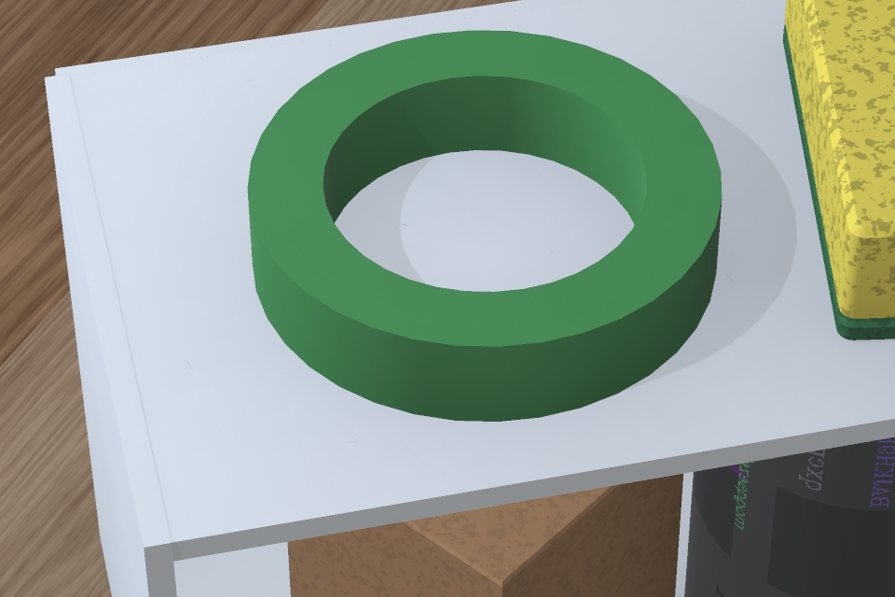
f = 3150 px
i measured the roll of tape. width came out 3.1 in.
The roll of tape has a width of 3.1 in.
